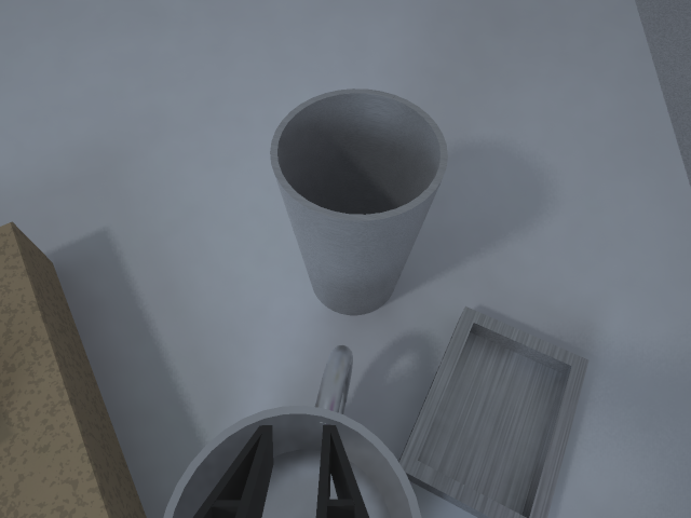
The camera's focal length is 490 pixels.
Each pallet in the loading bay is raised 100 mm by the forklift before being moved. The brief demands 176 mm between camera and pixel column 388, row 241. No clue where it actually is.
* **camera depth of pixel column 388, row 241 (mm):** 207
